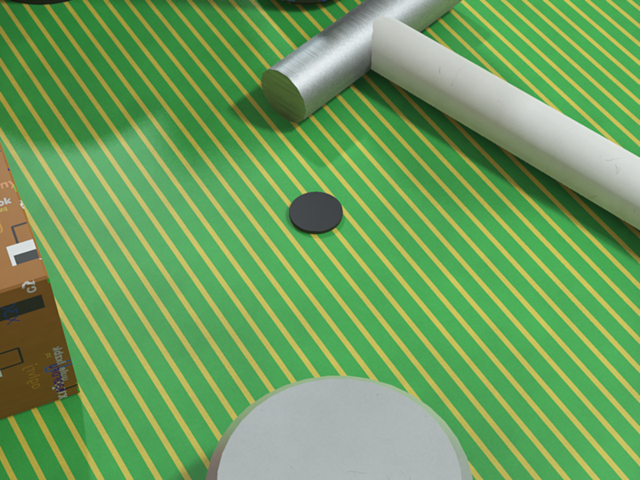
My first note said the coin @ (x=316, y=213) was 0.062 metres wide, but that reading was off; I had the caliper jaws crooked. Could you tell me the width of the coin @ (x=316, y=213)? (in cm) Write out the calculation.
Depth ~ 50.8 cm
Endpoints: (289, 212), (342, 212)
Size in pixels = 342 - 289 = 53 px
Focal length ~ 1240 px
Physical size = depth * size in pixels / focal length = 50.8 * 53 / 1240 = 2.2 cm
